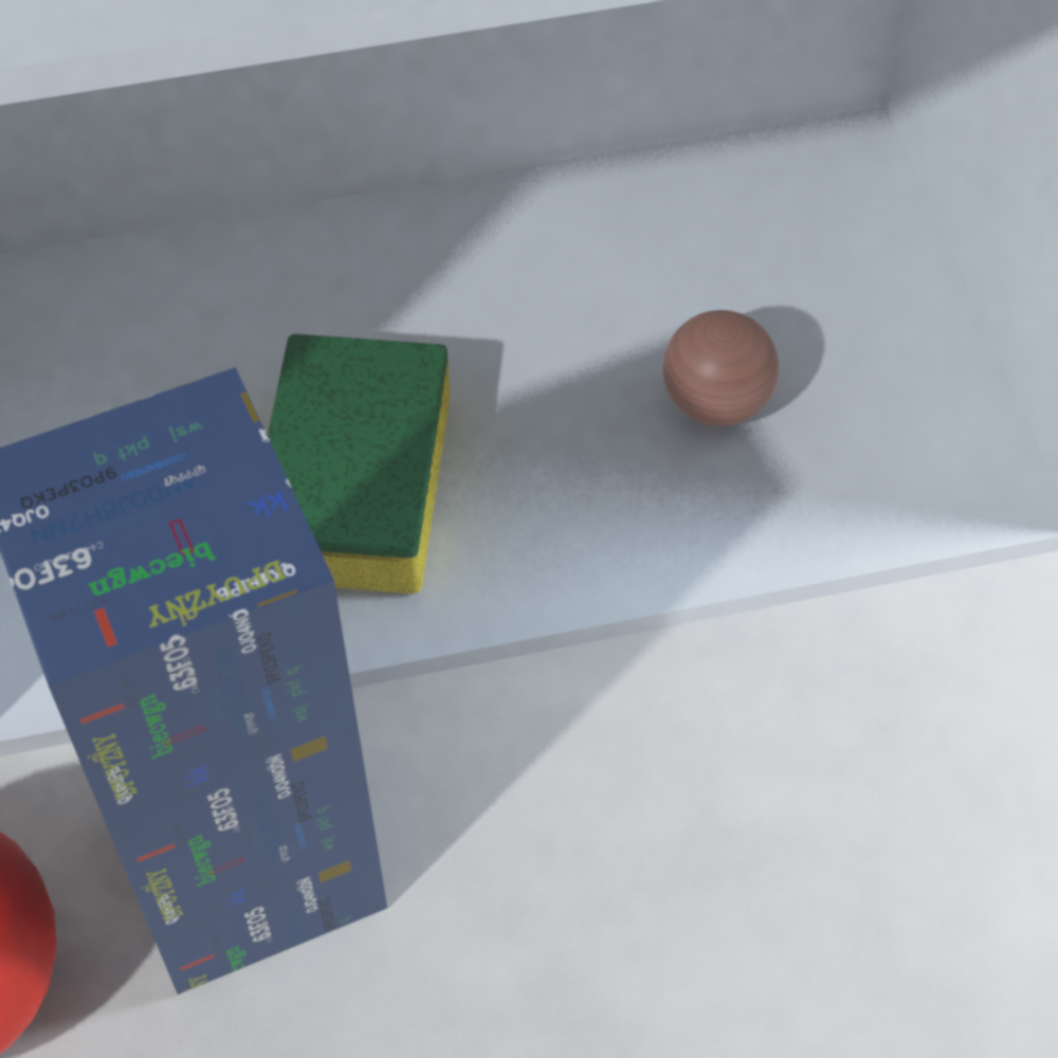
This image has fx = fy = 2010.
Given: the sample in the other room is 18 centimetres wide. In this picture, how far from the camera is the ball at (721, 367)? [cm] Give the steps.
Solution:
Real size: about 4.2 cm
Edges: (662, 368), (778, 368)
Size in the image = 778 - 662 = 116 px
Distance from the camera = focal length * real size / size in the image = 2010 * 4.2 / 116 = 72.8 cm
